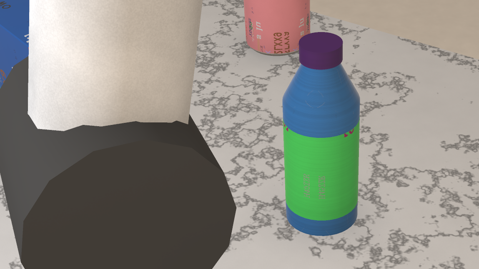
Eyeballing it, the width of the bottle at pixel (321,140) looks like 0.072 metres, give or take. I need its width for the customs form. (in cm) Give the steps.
Distance ~ 65.0 cm
Opposite edges: (283, 134), (359, 134)
Apparent size = 359 - 283 = 76 px
Focal length ~ 910 px
True size = distance * apparent size / focal length = 65.0 * 76 / 910 = 5.4 cm
